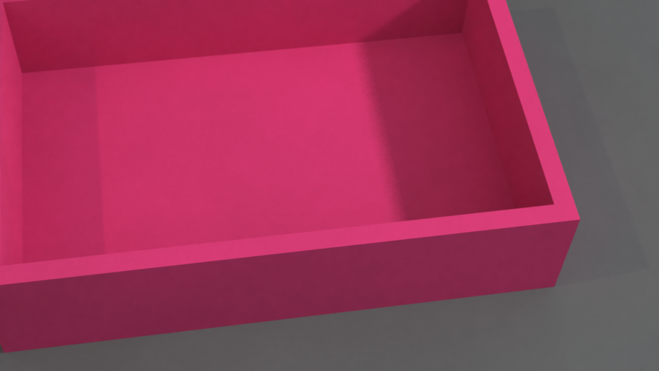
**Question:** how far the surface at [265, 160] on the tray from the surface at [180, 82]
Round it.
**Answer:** 4 centimetres

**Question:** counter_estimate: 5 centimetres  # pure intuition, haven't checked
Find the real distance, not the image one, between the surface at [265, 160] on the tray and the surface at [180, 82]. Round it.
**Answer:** 4 centimetres

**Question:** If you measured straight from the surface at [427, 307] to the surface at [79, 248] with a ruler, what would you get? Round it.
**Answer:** 10 centimetres

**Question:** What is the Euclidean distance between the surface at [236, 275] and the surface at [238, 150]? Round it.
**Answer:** 6 centimetres

